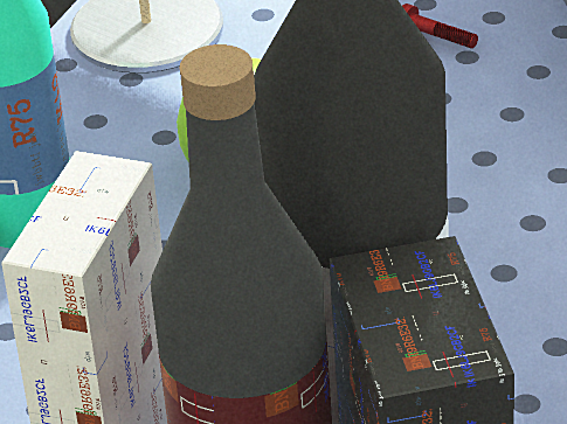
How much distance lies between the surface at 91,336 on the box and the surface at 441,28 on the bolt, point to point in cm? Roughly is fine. I'd say 49 cm.
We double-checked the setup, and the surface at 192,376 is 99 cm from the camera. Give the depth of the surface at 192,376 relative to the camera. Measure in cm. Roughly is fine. According to the information above, 99 cm.
